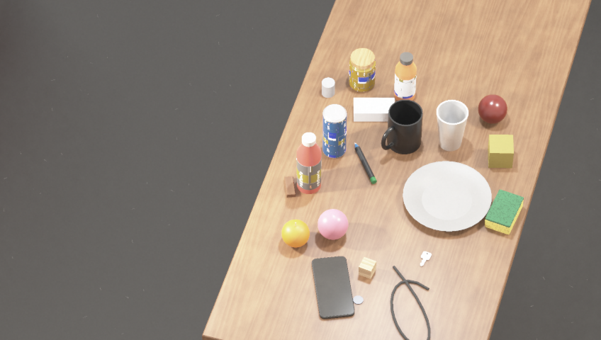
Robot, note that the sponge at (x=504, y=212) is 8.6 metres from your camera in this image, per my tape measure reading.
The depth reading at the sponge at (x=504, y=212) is 8.6 metres.
